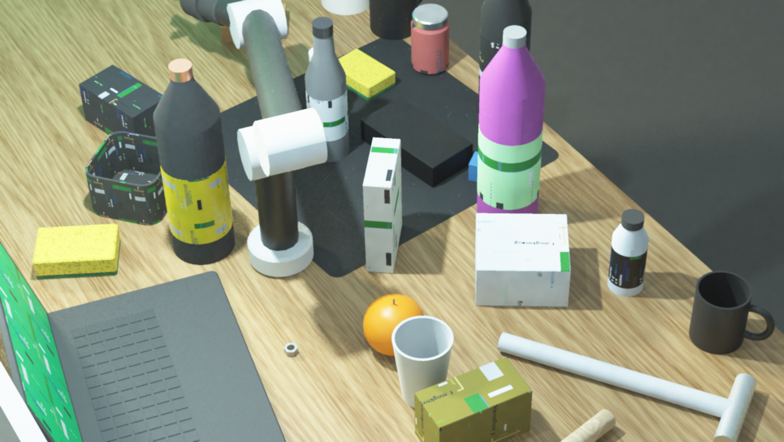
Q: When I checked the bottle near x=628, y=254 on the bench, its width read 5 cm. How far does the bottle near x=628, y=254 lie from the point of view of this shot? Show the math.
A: Physical size ≈ 5.0 cm (given)
Opposite edges: (611, 250), (646, 254)
Apparent size = √((646 − 611)² + (254 − 250)²) = 35 px
Focal length ≈ 1540 px
Distance from the camera = focal length × physical size ÷ apparent size = 1540 × 5.0 ÷ 35 = 220.0 cm
